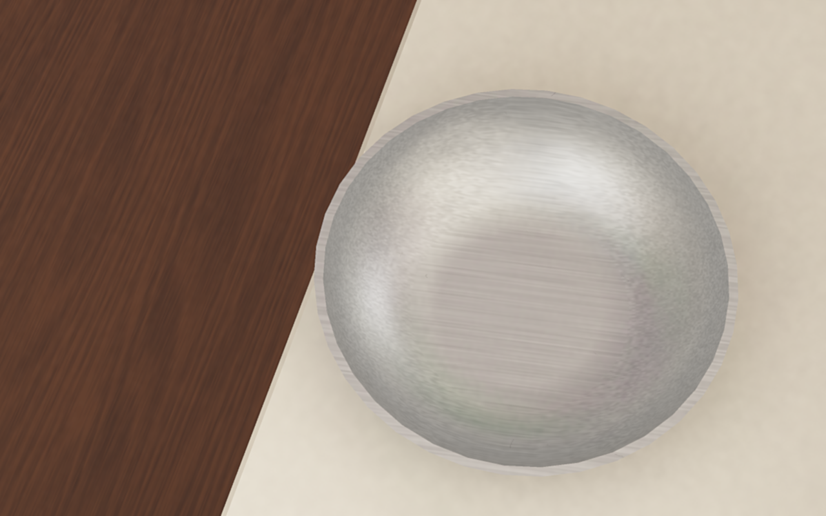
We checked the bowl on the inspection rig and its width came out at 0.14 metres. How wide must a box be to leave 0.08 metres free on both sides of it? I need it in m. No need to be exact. 0.3 metres
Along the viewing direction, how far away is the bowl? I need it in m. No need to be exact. 0.58 metres
